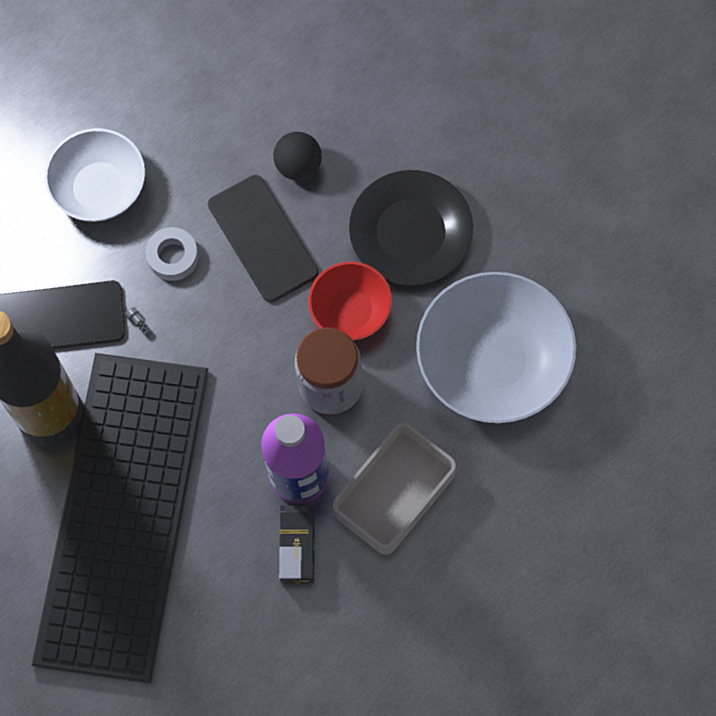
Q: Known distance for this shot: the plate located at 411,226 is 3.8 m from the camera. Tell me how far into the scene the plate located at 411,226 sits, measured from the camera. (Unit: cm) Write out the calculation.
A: Distance = 380.0 cm (as stated)
Answer: 380.0 cm
